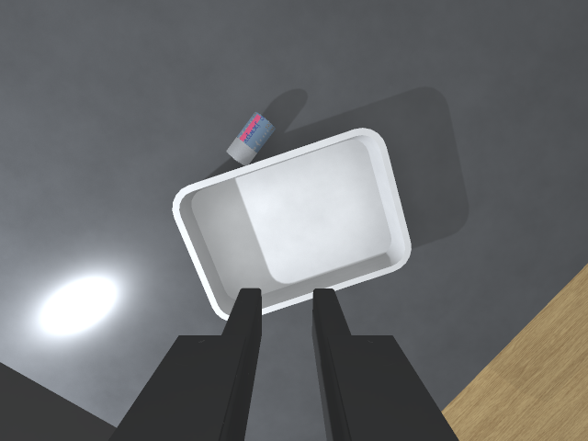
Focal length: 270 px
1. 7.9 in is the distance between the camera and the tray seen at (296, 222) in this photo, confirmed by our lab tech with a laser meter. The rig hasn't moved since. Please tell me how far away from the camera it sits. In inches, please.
7.9
